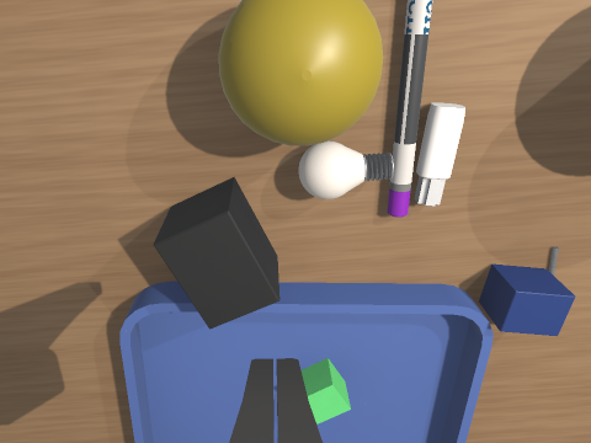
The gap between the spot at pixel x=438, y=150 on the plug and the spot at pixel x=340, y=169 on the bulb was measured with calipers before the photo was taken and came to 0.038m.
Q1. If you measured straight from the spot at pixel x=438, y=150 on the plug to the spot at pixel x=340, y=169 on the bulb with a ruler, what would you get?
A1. 0.038m

